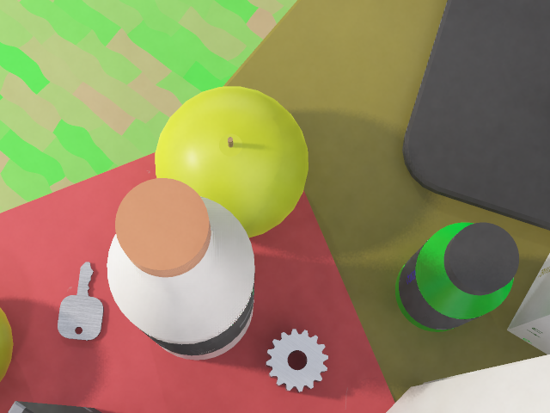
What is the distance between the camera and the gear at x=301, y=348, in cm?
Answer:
54 centimetres
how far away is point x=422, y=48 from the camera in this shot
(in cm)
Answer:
59.4 centimetres
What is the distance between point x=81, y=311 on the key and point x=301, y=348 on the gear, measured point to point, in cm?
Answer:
11.9 centimetres
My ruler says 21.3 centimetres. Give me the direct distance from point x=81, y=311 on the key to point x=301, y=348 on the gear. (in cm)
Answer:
21.3 centimetres
